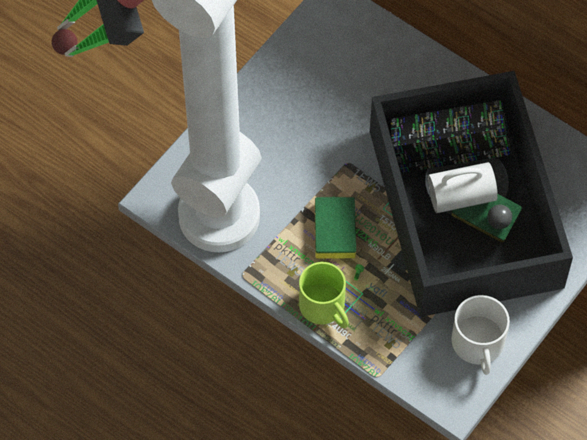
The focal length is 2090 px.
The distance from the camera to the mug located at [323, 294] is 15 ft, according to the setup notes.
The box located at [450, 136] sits 15 ft from the camera.
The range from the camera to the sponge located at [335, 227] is 15 ft.
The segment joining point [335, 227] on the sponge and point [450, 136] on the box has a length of 1 ft.
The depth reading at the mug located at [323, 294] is 15 ft.
